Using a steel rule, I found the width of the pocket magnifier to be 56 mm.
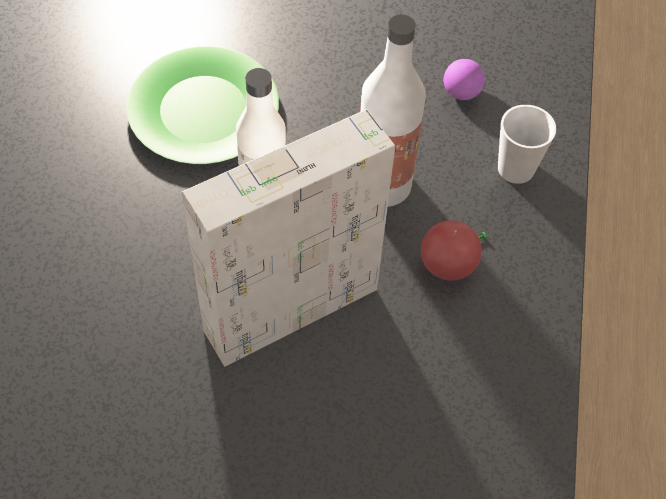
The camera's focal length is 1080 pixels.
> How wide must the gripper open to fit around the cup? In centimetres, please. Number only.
6.4
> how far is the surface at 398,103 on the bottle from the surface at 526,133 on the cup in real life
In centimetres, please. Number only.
25.8
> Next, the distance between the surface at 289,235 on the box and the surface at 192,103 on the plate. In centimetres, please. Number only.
44.1
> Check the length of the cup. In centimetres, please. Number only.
10.5
